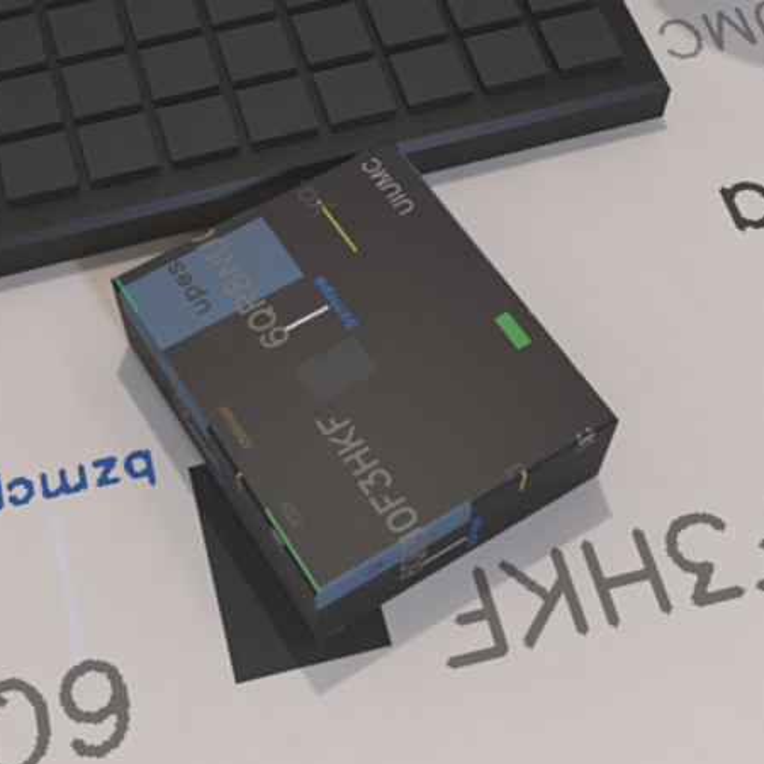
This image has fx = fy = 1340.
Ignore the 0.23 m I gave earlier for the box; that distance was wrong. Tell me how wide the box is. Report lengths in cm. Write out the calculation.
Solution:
Depth ≈ 27.8 cm
Edges: (209, 469), (505, 280)
Apparent size = sqrt((505 - 209)^2 + (469 - 280)^2) = 351 px
True size = depth * apparent size / focal length = 27.8 * 351 / 1340 = 7.3 cm
